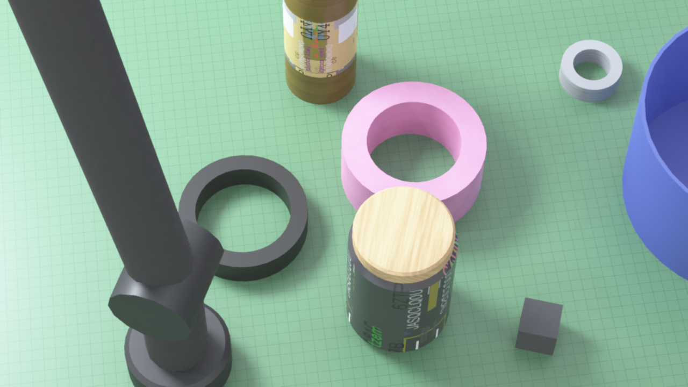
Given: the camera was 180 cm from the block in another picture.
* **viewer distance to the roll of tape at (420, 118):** 142 cm
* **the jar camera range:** 123 cm
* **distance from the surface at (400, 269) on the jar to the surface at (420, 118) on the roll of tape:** 22 cm
